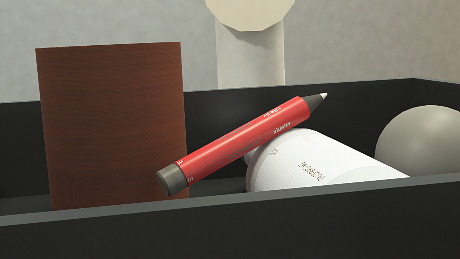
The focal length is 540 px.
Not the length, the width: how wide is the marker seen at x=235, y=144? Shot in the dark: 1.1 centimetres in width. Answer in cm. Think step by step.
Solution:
Distance from the camera ≈ 29.1 cm
Opposite edges: (237, 128), (249, 151)
Size in the image = √((249 - 237)² + (151 - 128)²) = 26 px
True size = distance from the camera · size in the image / focal length = 29.1 · 26 / 540 = 1.4 cm
